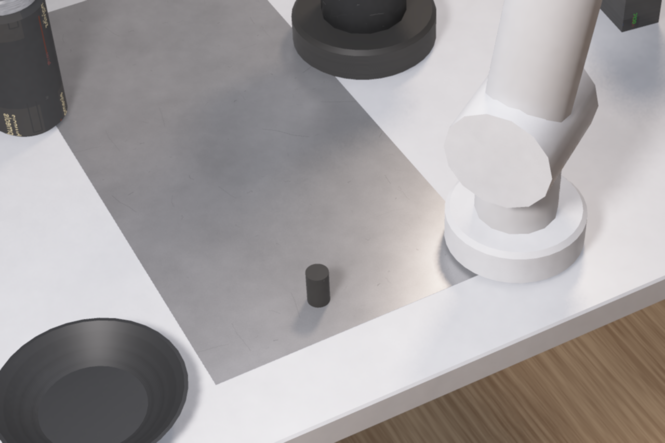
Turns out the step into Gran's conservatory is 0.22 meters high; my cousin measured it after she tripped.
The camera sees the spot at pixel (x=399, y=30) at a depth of 1.342 meters.
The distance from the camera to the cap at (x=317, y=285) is 1.117 meters.
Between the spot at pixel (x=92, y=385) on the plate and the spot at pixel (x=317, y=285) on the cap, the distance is 0.189 meters.
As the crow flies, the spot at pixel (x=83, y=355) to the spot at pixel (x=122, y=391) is 0.046 meters.
